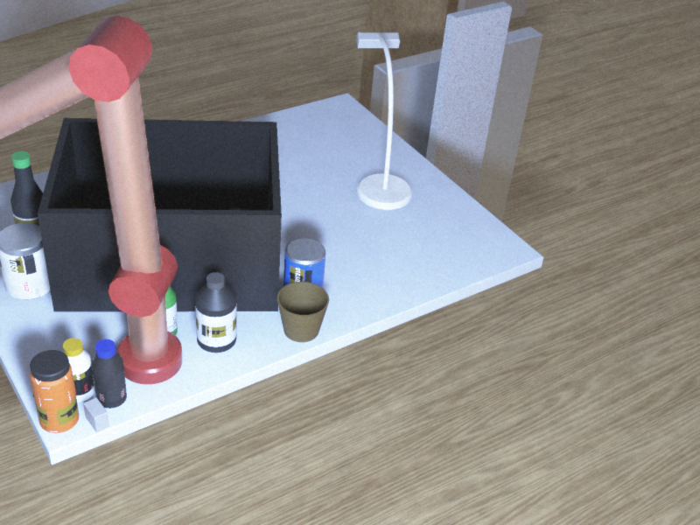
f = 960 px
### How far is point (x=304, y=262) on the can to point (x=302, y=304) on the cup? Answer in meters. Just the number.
0.08

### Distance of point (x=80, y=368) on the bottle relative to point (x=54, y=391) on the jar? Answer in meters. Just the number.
0.08

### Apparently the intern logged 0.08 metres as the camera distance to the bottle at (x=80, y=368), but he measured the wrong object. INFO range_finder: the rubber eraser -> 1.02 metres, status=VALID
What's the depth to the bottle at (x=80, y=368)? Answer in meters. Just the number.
1.51

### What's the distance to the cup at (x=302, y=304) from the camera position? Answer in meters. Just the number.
1.73

